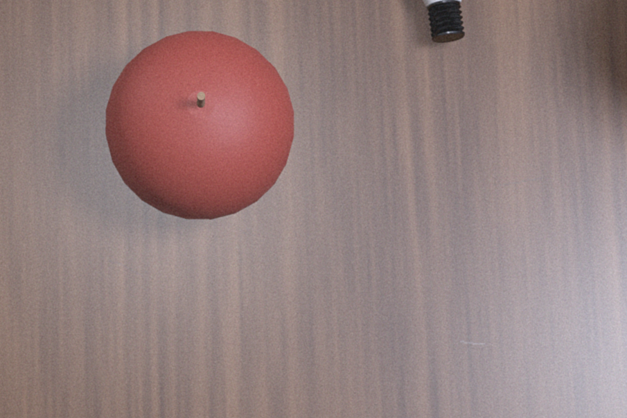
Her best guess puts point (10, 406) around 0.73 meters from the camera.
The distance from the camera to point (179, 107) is 0.56 meters.
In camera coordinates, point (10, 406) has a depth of 0.59 meters.
